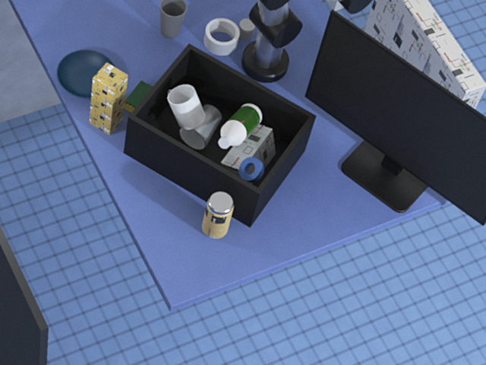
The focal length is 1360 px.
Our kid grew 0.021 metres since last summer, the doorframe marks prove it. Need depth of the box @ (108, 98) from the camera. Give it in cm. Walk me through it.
True size ≈ 8.9 cm
Edges: (91, 96), (124, 100)
Size in pixels = √((124 − 91)² + (100 − 96)²) = 33 px
Distance from the camera = focal length × true size / size in pixels = 1360 × 8.9 / 33 = 366.8 cm
